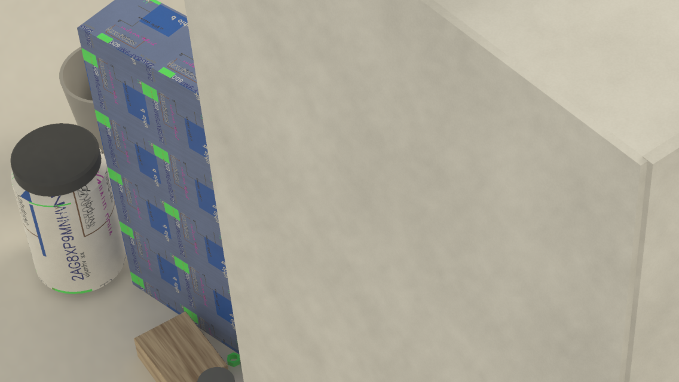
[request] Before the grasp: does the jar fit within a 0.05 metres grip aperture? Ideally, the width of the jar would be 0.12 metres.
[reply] No
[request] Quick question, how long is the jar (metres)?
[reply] 0.14
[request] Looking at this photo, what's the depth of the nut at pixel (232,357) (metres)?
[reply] 1.31
